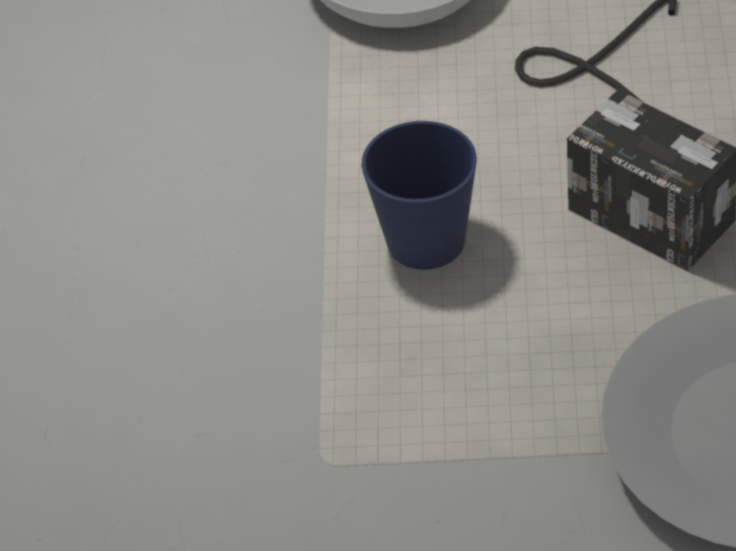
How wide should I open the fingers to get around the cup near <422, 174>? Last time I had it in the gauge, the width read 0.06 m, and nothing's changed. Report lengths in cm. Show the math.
True span: about 6.0 cm, as given
There's nothing to calculate: the width is 6.0 cm.
